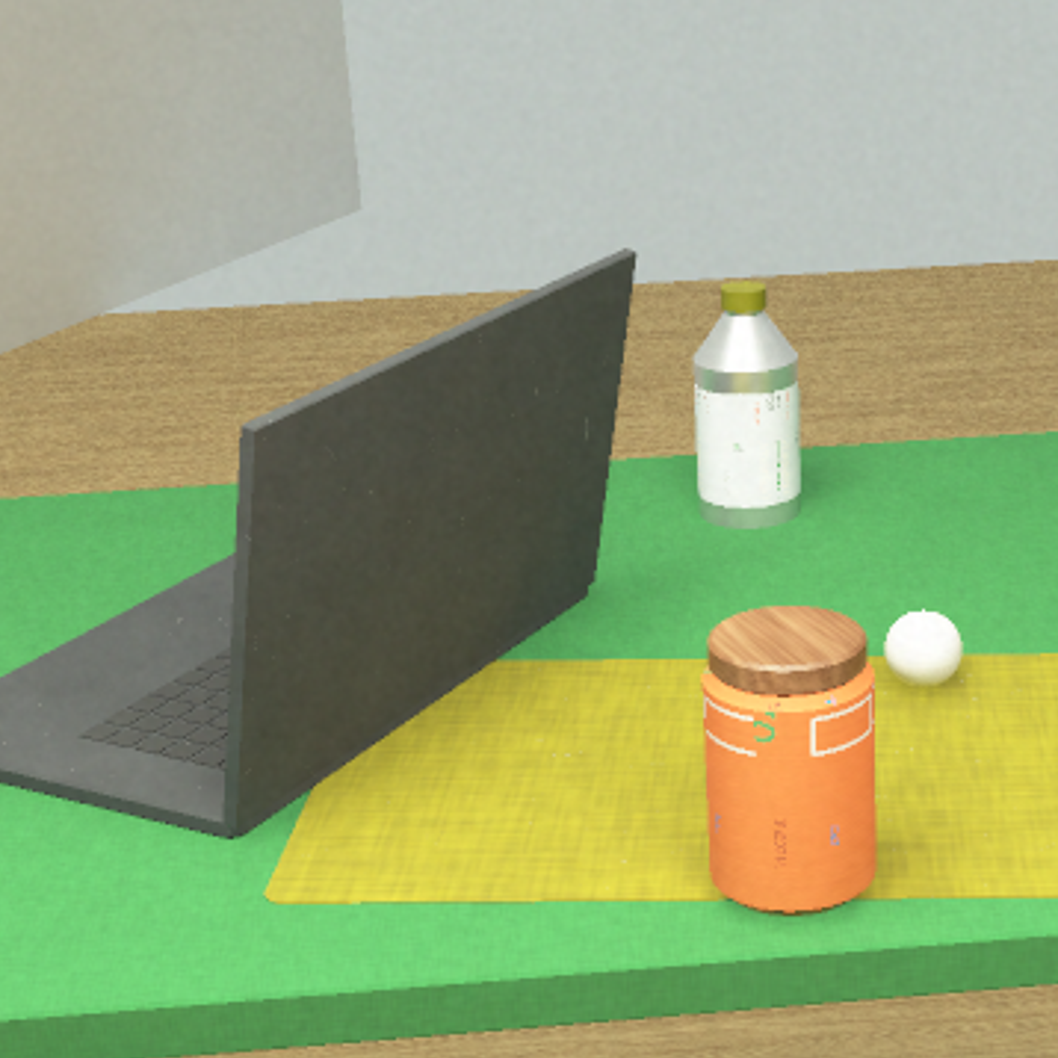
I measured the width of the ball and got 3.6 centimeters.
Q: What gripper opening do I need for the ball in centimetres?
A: 3.6 centimeters
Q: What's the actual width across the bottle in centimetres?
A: 5.6 centimeters
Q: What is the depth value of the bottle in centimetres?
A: 124.7 centimeters
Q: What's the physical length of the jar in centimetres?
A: 11.9 centimeters
